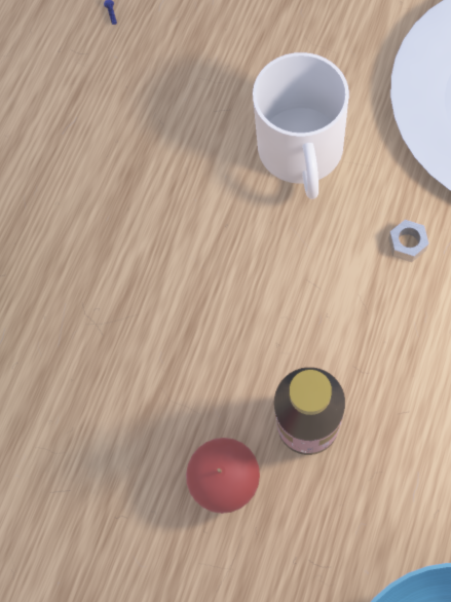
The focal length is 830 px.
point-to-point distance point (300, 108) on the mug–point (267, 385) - 0.28 meters
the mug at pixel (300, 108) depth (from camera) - 0.81 meters
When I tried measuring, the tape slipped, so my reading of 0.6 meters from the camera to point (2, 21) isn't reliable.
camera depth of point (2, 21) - 0.88 meters
